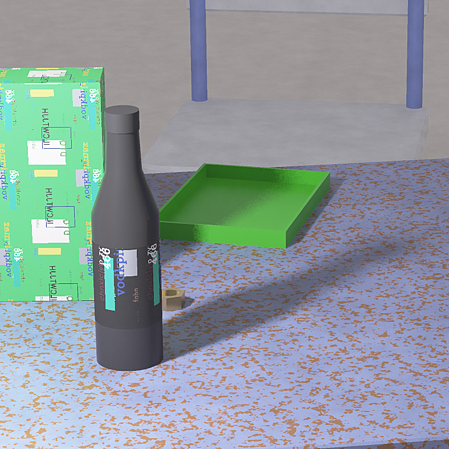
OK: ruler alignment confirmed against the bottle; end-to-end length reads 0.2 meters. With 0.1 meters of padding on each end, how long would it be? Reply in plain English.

It works out to 0.4 meters.

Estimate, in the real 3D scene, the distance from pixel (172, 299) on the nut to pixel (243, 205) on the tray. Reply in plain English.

As the crow flies, pixel (172, 299) on the nut to pixel (243, 205) on the tray is 0.26 meters.

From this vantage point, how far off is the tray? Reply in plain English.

Measured from the camera, the tray is 1.8 meters away.

